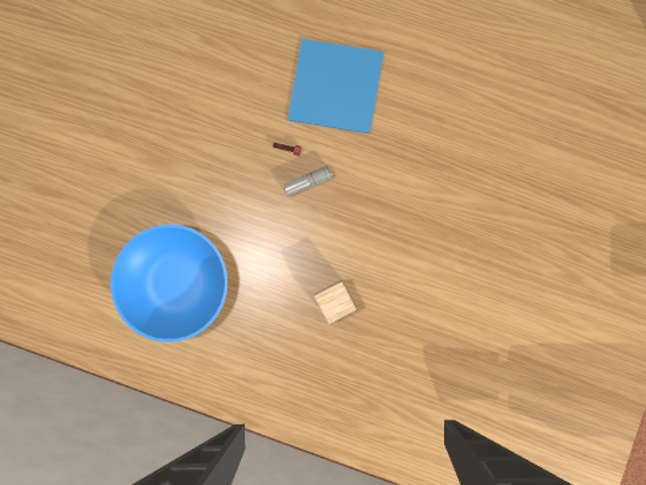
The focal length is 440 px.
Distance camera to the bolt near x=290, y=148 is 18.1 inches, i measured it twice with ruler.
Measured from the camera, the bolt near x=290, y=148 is 18.1 inches away.
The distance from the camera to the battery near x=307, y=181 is 17.7 inches.
